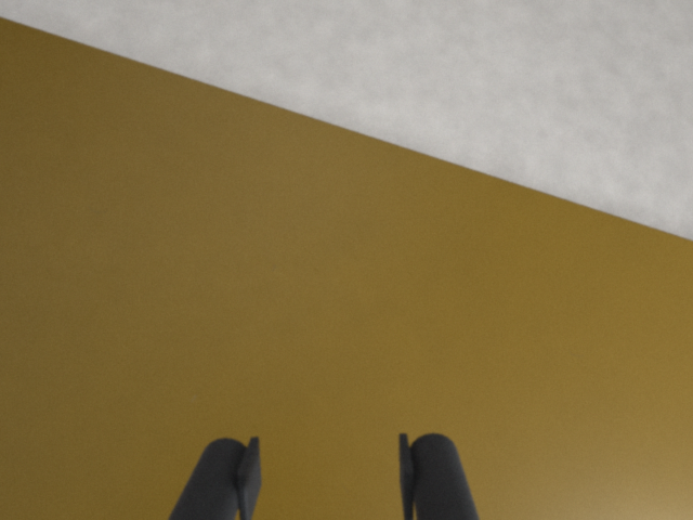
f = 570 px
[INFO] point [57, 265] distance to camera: 0.292 meters
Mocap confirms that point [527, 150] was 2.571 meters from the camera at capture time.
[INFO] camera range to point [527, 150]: 2.571 meters
